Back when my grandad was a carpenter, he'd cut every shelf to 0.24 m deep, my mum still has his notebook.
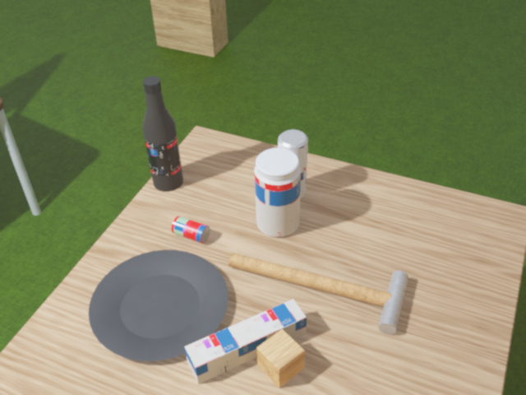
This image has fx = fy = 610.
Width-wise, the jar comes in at 0.07 m.
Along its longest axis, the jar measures 0.16 m.
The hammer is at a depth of 0.99 m.
